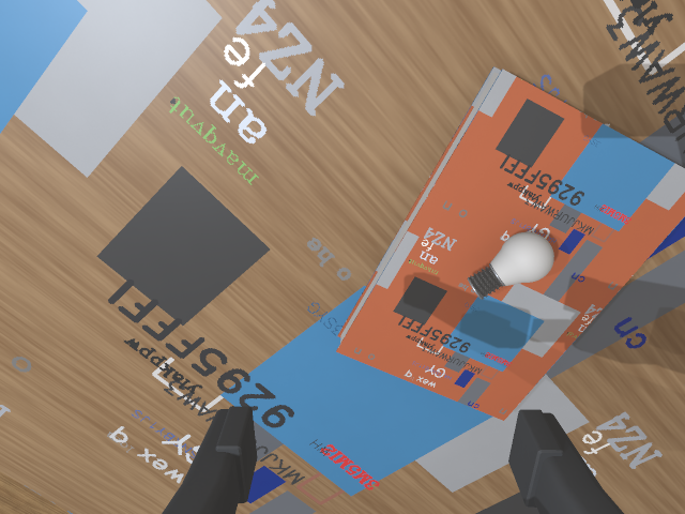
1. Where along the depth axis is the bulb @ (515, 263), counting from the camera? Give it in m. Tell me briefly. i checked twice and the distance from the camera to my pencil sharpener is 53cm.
Somewhere near 0.217 m.
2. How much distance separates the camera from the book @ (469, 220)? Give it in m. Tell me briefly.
0.232 m or so.
